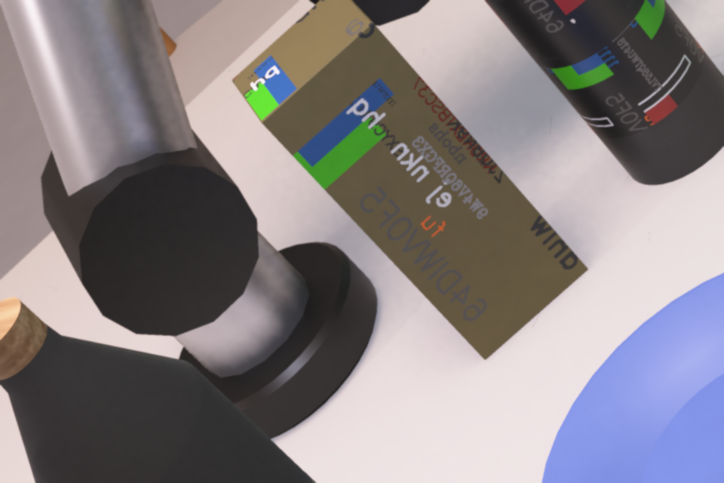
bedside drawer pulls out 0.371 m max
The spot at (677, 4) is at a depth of 1.315 m.
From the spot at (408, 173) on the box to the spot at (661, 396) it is 0.182 m.
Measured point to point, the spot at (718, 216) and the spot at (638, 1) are 0.123 m apart.
